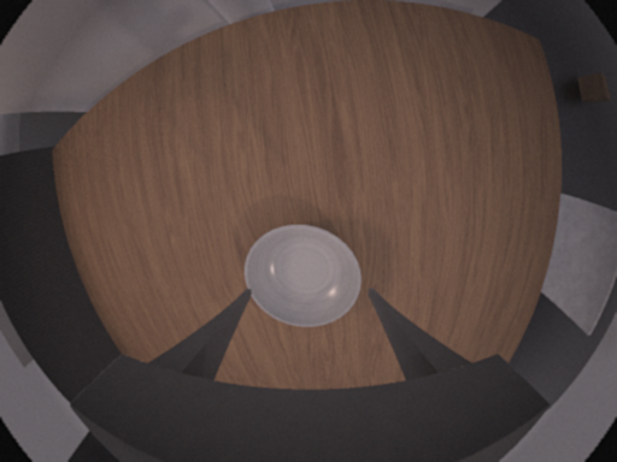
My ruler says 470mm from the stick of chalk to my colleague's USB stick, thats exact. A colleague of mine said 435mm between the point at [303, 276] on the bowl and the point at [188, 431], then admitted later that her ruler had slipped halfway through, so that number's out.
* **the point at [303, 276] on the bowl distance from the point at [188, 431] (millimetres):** 275
